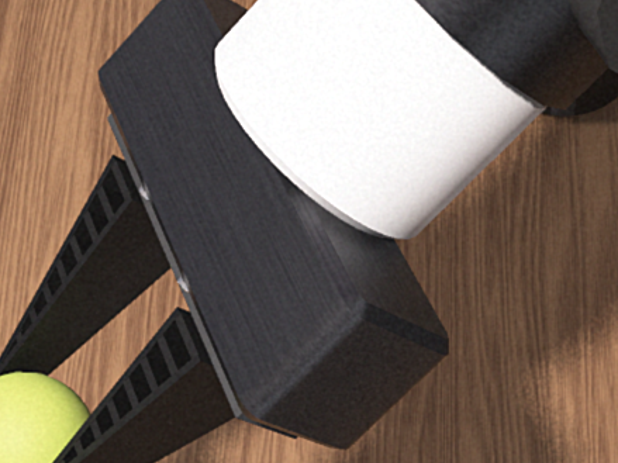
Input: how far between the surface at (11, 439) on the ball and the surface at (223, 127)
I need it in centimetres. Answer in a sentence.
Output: That's roughly 10 cm.
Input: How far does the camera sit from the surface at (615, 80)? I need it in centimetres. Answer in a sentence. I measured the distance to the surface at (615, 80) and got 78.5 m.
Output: 78.5 m can't be right. It looks like about 78.5 cm.
